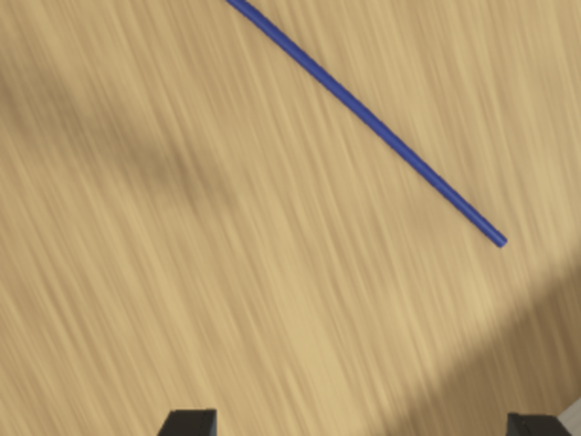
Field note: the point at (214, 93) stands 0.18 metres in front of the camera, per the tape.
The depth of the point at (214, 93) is 0.18 metres.
